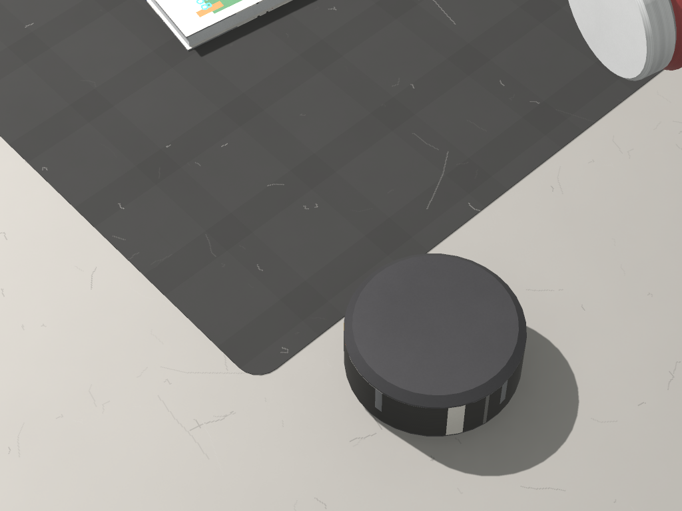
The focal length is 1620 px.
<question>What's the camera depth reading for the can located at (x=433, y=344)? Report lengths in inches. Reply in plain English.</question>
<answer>Roughly 29.2 inches.</answer>
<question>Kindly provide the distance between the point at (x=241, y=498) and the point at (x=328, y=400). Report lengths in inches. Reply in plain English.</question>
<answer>Estimated: 2.5 inches.</answer>
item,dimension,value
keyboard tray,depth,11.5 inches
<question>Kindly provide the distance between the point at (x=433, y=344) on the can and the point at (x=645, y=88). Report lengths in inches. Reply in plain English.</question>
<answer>Roughly 8.8 inches.</answer>
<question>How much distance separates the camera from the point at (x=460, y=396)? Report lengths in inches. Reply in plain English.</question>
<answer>28.6 inches or so.</answer>
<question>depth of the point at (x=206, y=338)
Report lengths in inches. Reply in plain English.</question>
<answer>The point at (x=206, y=338) sits about 30.9 inches away.</answer>
